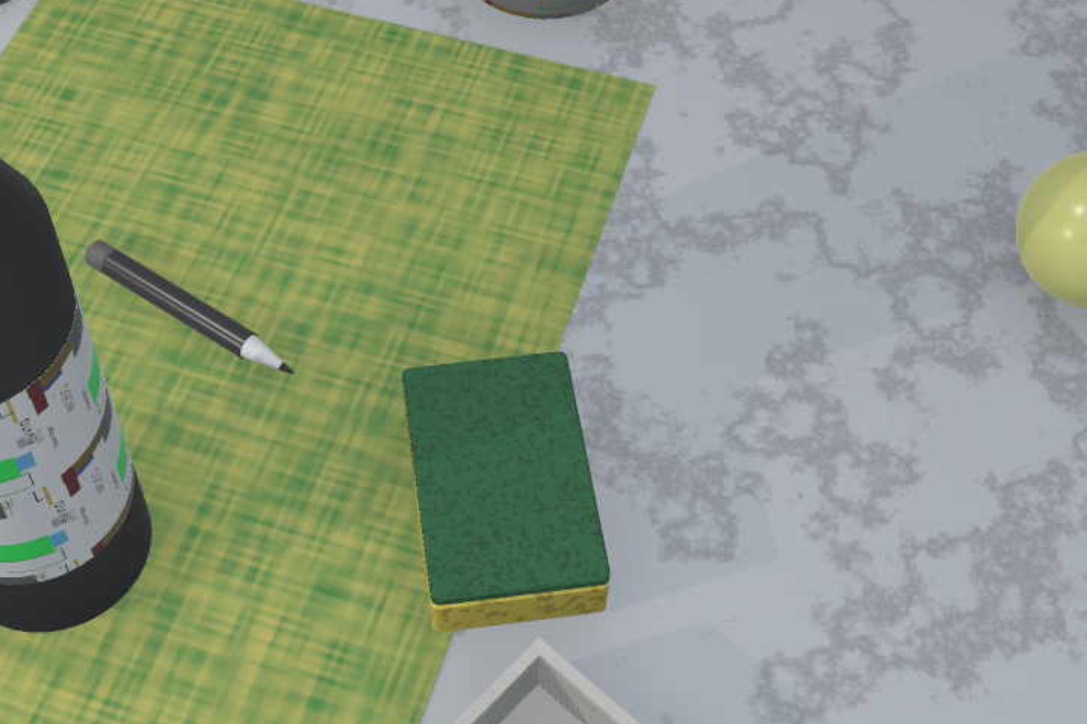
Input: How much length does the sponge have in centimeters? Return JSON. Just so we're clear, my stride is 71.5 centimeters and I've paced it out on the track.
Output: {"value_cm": 10.5}
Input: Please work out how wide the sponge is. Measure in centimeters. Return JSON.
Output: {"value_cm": 6.6}
